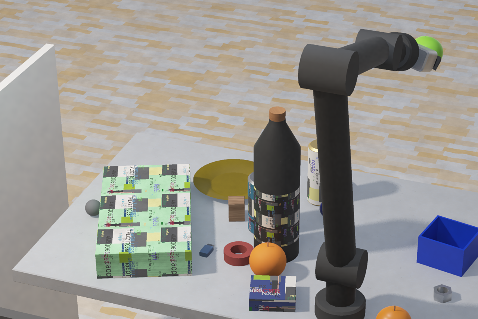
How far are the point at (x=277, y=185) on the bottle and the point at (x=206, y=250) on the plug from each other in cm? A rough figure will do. 22 cm
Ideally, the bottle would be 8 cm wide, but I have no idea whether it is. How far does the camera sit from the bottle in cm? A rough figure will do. 235 cm
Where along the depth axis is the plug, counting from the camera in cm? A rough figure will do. 246 cm
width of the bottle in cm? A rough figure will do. 9 cm
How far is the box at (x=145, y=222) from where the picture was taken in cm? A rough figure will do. 247 cm
